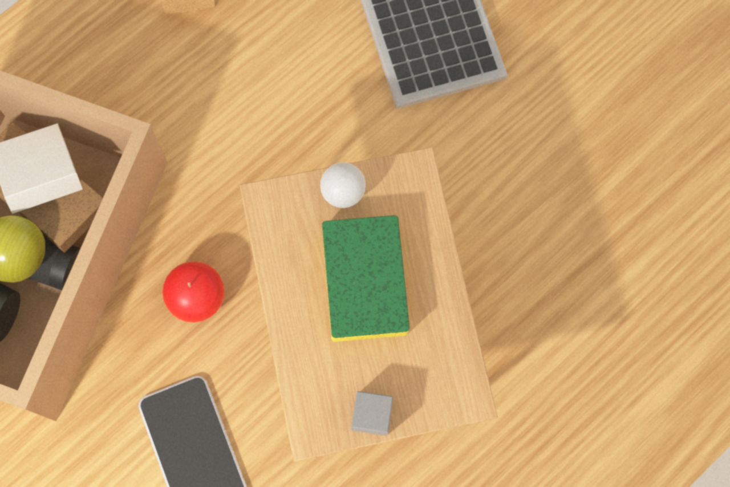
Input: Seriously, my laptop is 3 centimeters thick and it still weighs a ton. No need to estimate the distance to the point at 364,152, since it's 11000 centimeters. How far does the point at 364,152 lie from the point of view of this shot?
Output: Roughly 123.8 centimeters. The 11000 centimeters figure must have the wrong number or unit.
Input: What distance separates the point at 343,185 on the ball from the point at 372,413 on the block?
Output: The distance is about 21.1 centimeters.
